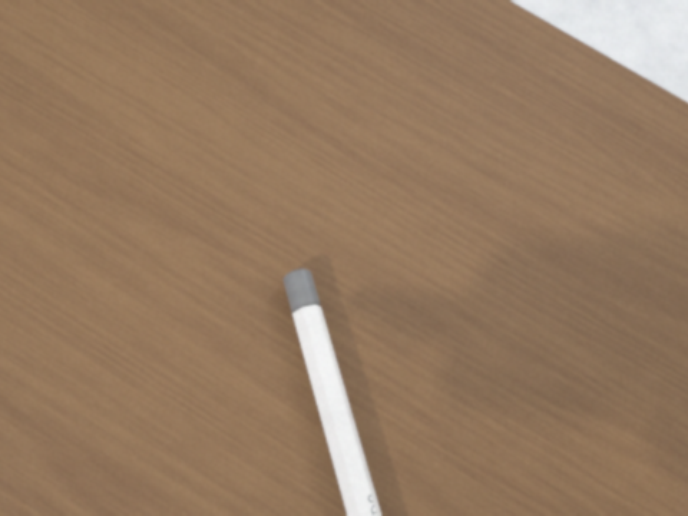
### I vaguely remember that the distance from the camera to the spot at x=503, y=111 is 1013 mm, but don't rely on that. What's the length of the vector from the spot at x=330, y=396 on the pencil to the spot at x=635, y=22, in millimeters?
Roughly 1469 mm in a straight line.

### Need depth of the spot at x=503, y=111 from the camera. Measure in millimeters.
It's 258 mm away.

